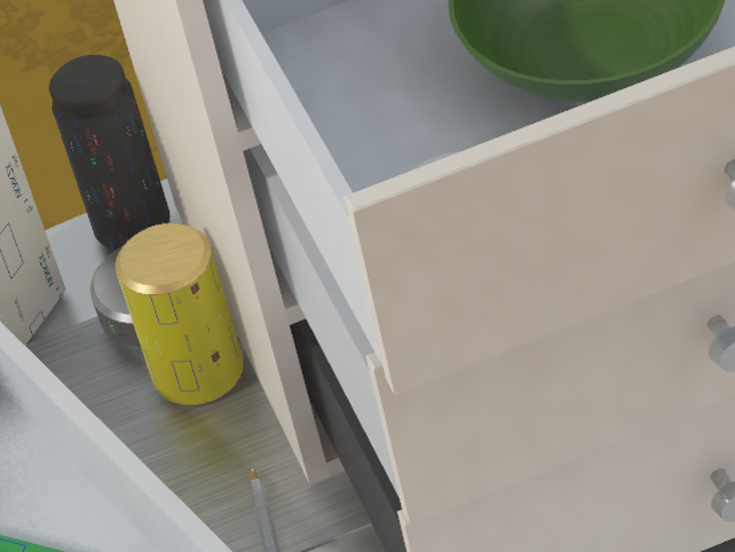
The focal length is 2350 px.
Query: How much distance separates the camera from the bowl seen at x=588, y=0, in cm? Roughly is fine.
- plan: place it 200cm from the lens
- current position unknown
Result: Approx. 138cm
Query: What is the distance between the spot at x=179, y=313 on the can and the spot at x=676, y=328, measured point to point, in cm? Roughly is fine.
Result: Approx. 40cm
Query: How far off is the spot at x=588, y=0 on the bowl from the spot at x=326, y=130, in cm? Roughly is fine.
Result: Approx. 17cm
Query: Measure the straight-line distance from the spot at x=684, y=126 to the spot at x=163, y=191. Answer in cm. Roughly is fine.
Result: Approx. 69cm
